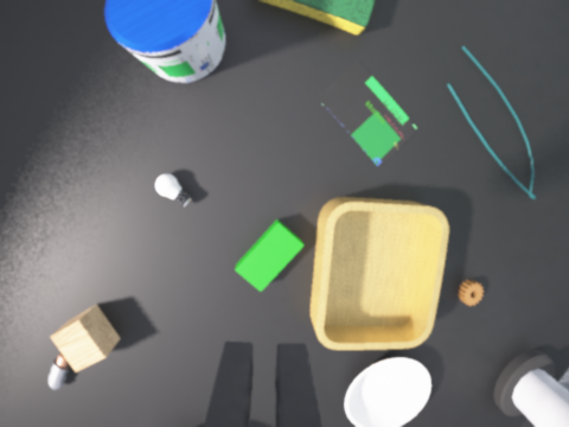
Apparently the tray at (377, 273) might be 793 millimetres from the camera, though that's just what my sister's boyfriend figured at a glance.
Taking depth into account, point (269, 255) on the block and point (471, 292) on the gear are 212 millimetres apart.
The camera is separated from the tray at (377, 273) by 356 millimetres.
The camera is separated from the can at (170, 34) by 213 millimetres.
